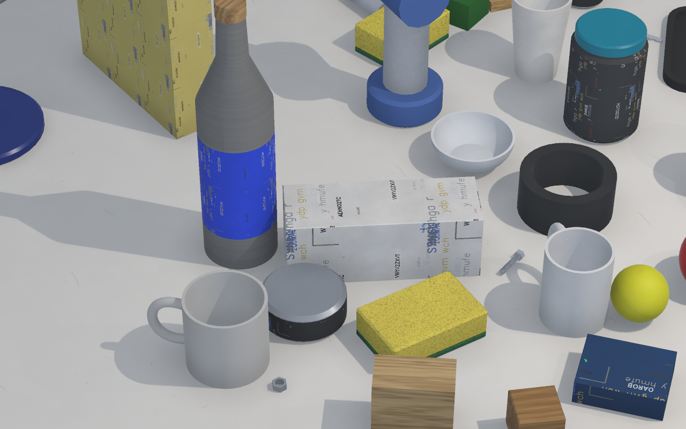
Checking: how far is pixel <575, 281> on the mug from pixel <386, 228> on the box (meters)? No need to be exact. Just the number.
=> 0.2
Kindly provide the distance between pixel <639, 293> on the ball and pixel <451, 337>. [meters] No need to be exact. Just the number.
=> 0.2
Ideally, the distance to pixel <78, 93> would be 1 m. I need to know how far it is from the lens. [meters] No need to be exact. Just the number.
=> 2.1
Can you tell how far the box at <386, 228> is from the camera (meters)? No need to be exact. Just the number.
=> 1.8
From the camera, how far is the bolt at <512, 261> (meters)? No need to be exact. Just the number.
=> 1.9
